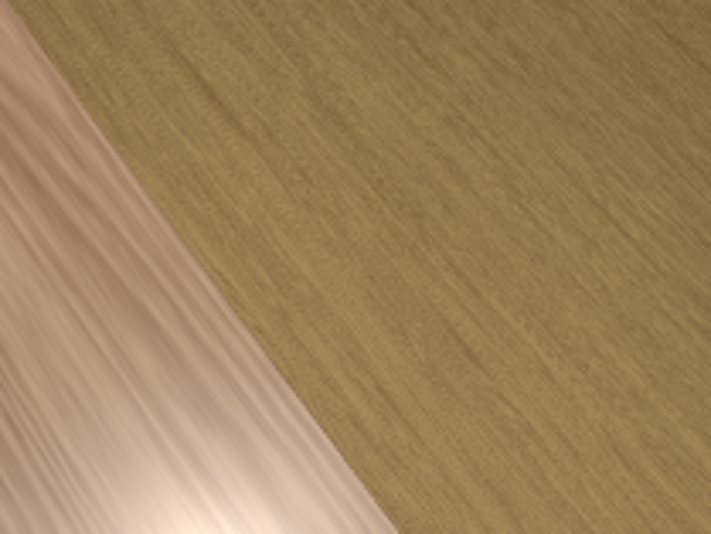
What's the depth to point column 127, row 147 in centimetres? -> Roughly 133 cm from the viewpoint.
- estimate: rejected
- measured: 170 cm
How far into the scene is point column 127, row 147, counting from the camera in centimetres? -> From what you told me, 170 cm.
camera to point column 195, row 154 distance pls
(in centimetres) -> It's 172 cm away.
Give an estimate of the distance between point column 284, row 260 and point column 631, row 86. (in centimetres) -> Straight line: 72 cm.
